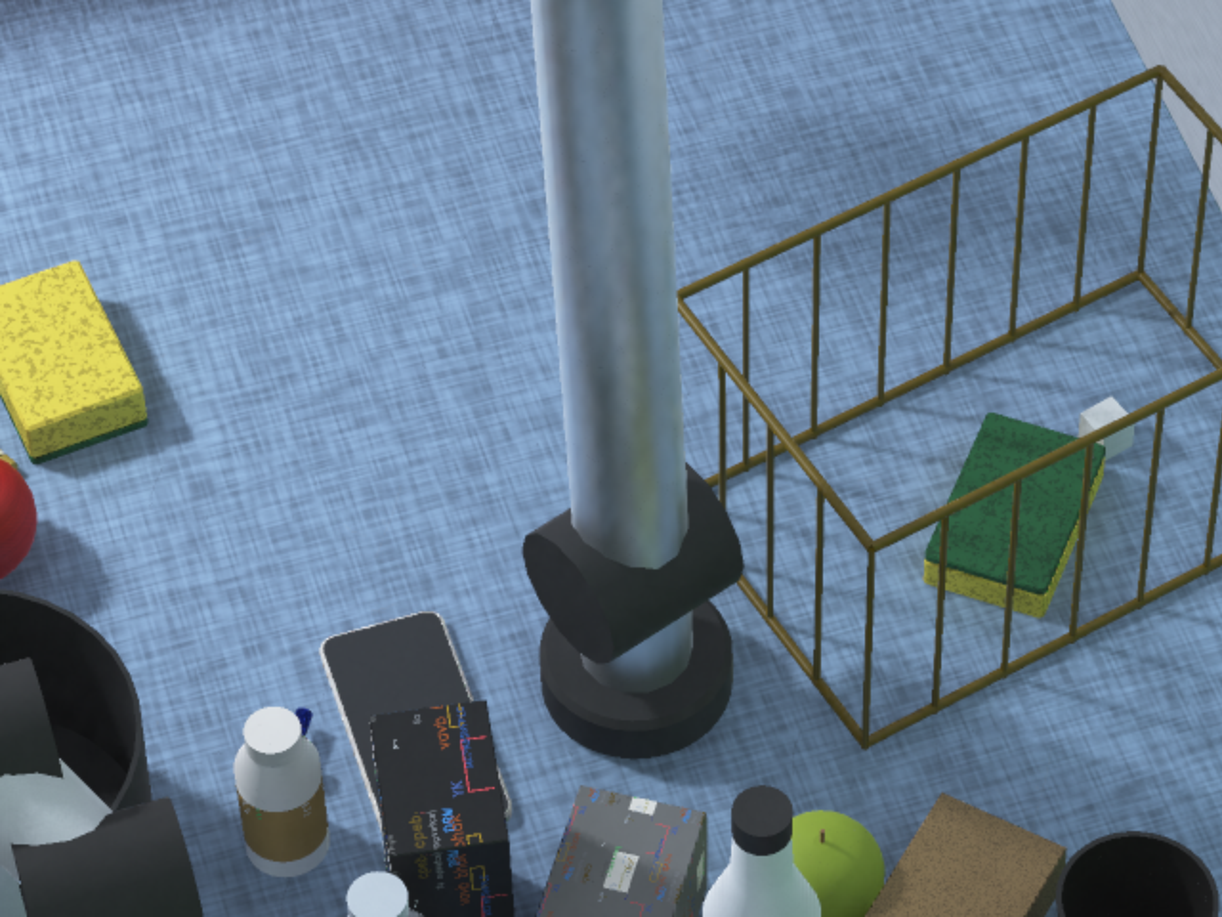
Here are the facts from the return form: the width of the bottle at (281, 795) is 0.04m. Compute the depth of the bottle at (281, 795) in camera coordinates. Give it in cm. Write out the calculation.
True span = 4.0 cm (from the question)
Opposite edges: (239, 797), (320, 786)
Span in pixels = √((320 − 239)² + (797 − 786)²) = 82 px
Focal length ≈ 4720 px
Depth = focal length × true span / span in pixels = 4720 × 4.0 / 82 = 230.2 cm
